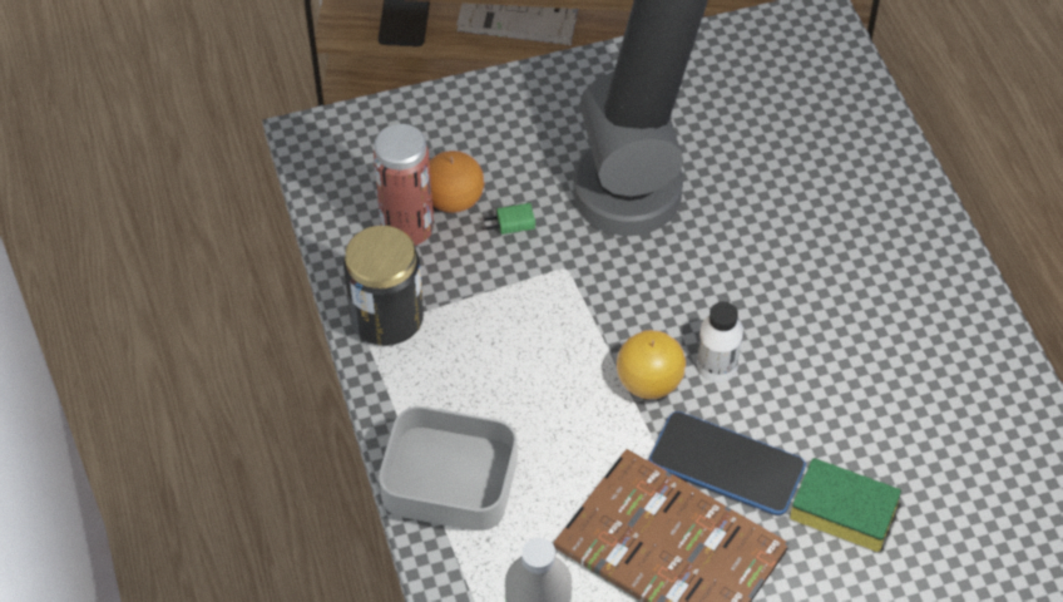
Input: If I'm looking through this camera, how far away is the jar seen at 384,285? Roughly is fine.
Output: Approx. 2.1 meters
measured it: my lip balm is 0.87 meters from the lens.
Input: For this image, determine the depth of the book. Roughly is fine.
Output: Approx. 2 meters
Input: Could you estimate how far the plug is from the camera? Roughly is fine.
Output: Approx. 2.3 meters
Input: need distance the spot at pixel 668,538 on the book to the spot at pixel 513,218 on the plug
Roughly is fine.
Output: Approx. 0.4 meters
